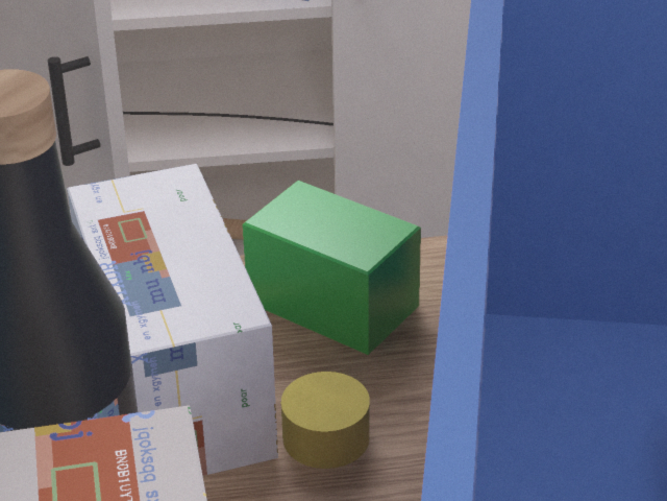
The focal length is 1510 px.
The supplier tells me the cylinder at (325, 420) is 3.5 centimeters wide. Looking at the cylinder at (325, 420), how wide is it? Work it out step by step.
True span ≈ 3.5 cm (your figure)
There's nothing to calculate: the width is 3.5 cm.
